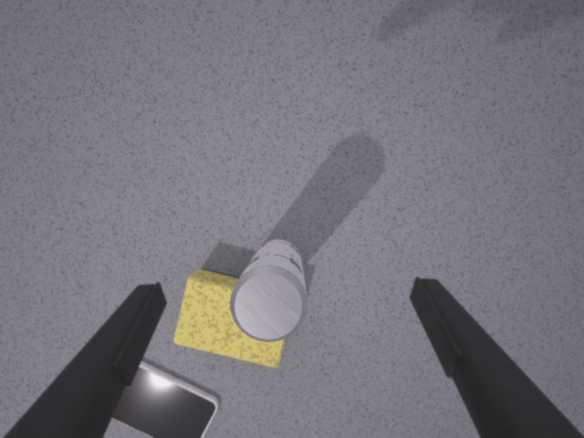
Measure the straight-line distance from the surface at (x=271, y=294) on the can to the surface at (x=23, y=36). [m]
0.39 m
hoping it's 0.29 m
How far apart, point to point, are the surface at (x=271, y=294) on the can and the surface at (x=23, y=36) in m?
0.39 m
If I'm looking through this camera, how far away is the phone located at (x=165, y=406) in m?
0.323 m
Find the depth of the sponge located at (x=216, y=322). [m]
0.282 m
